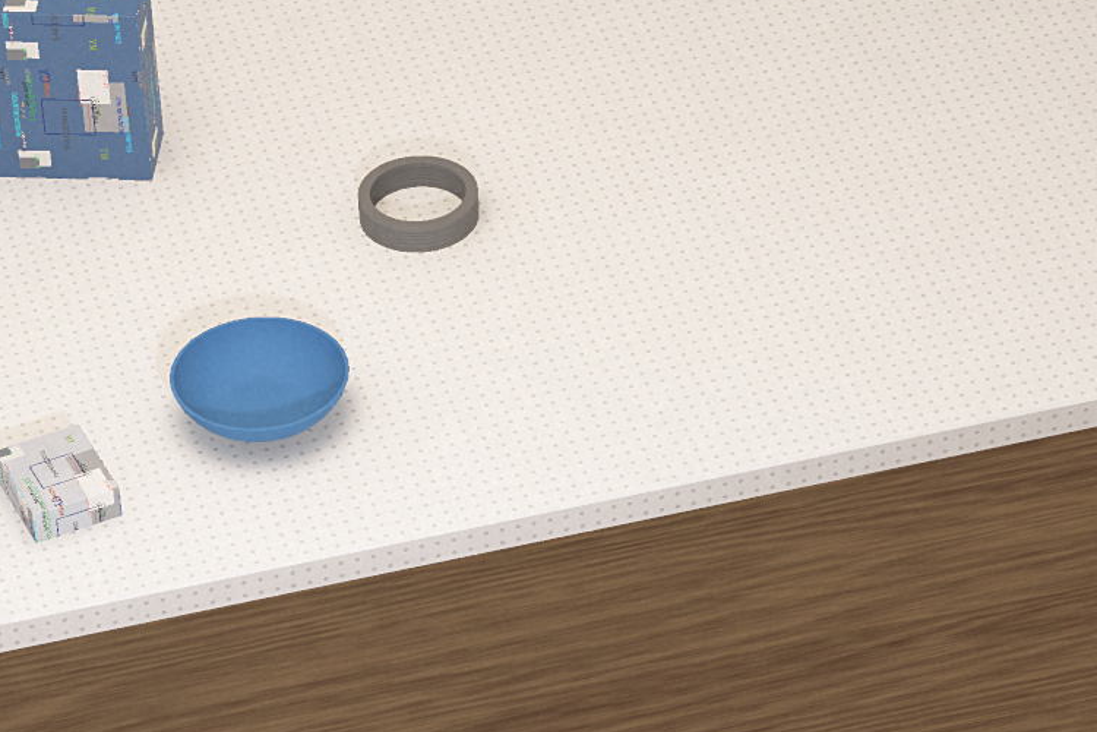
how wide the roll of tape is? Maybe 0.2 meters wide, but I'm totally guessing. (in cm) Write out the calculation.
Depth ≈ 395.5 cm
Opposite edges: (359, 204), (477, 204)
Span in the image = 477 - 359 = 118 px
Focal length ≈ 5040 px
True span = depth · span in the image / focal length = 395.5 · 118 / 5040 = 9.3 cm
